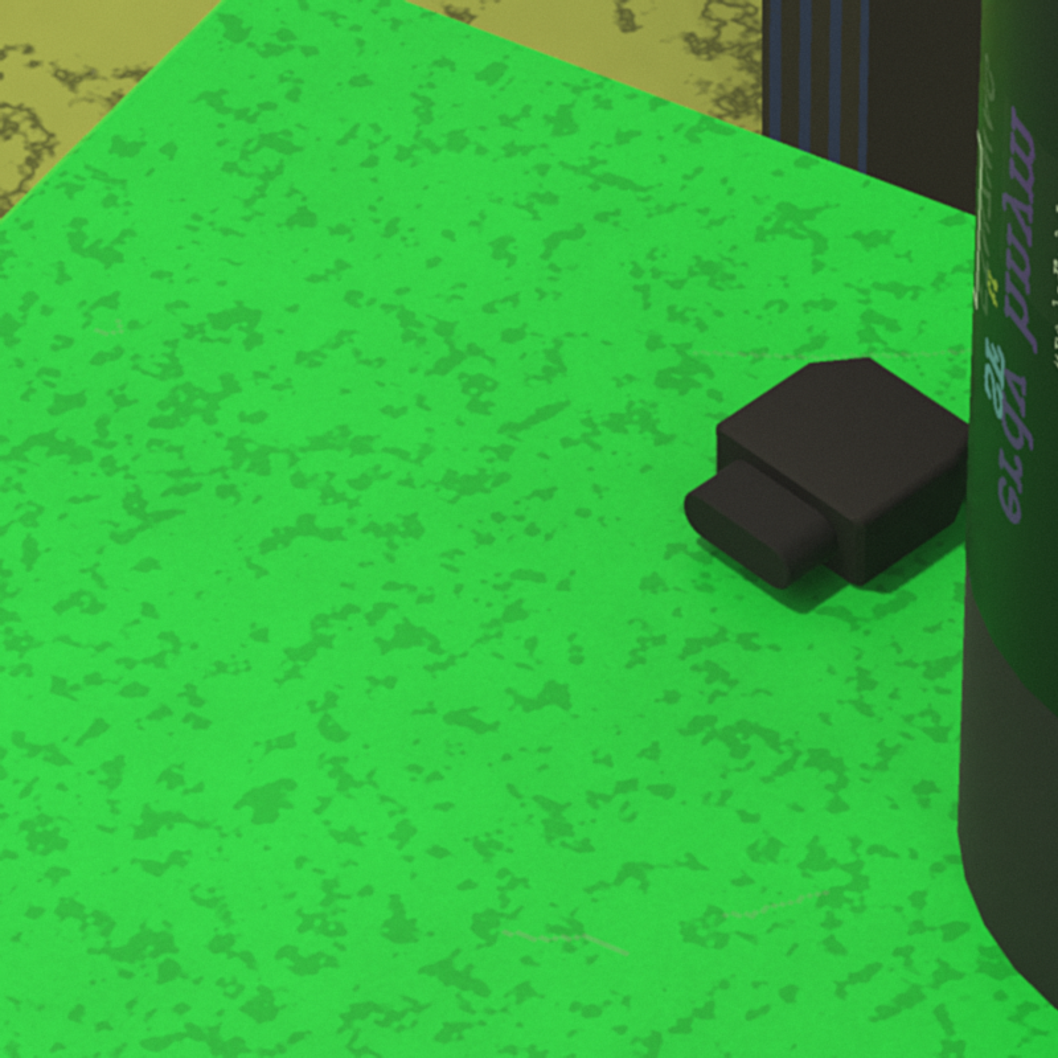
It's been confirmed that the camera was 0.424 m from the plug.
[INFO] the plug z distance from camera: 0.424 m
